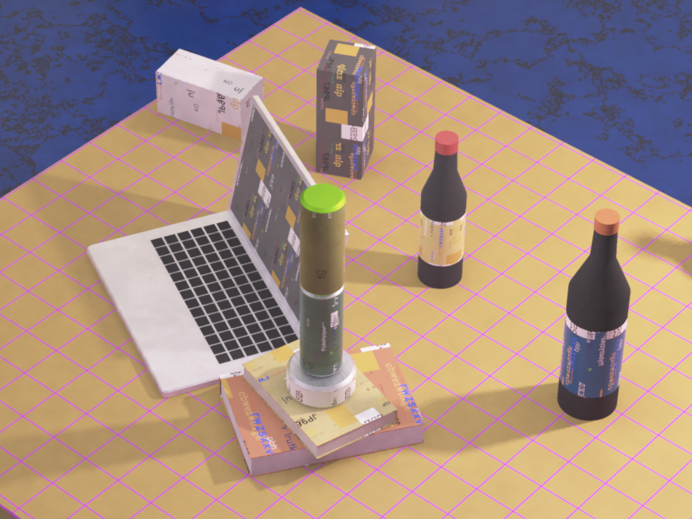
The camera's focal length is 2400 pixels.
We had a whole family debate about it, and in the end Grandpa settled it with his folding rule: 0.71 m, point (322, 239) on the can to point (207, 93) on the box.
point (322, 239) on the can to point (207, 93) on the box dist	0.71 m.
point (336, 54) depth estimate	3.42 m.
